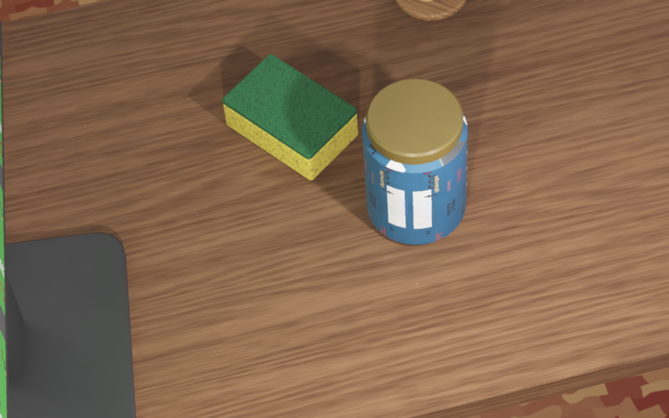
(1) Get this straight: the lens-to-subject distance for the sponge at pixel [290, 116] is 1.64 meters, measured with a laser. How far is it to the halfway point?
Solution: 0.82 meters
